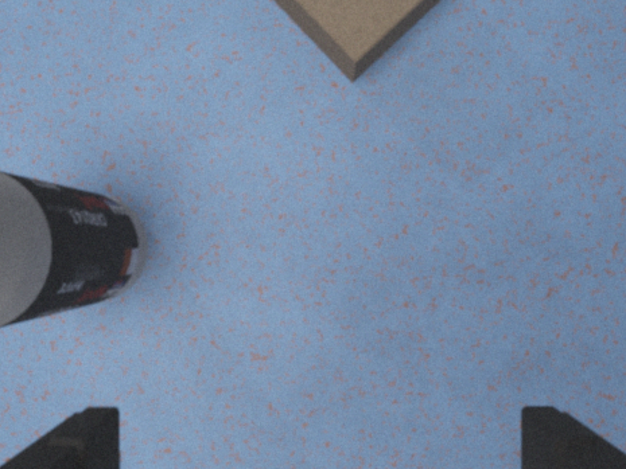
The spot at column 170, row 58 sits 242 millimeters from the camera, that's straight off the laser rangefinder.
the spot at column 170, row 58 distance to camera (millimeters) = 242
